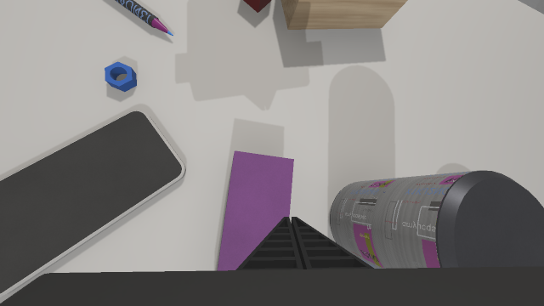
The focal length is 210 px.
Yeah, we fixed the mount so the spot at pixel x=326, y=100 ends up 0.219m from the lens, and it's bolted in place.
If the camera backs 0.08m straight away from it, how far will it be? It works out to 0.299m.
